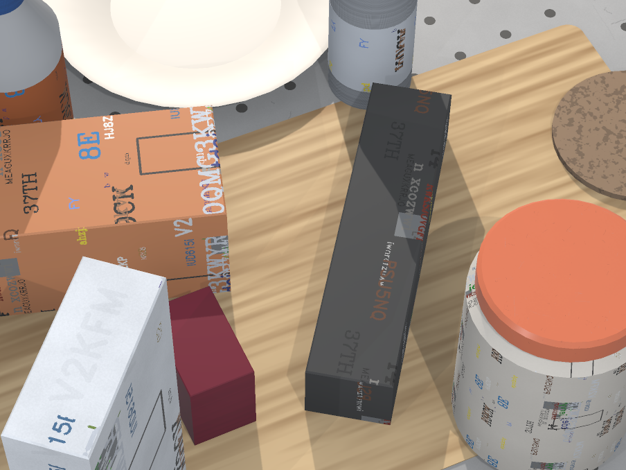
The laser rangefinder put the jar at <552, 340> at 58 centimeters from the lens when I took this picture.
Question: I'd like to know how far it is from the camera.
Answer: 58 centimeters.

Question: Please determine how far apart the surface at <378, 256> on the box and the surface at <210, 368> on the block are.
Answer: It comes to 8 centimeters.

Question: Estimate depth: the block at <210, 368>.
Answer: That's 64 centimeters.

